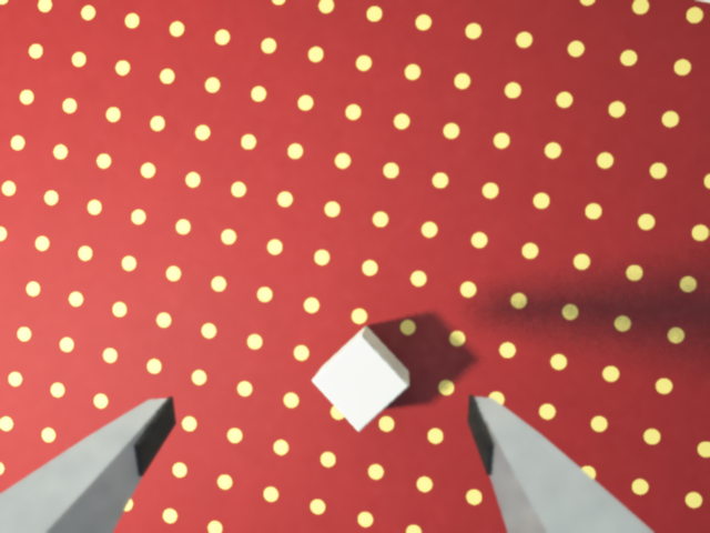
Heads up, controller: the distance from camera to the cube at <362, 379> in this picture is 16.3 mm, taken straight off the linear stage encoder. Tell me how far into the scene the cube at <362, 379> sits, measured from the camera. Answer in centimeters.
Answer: About 16.3 centimeters, going by the photo. Is 16.3 mm a typo?
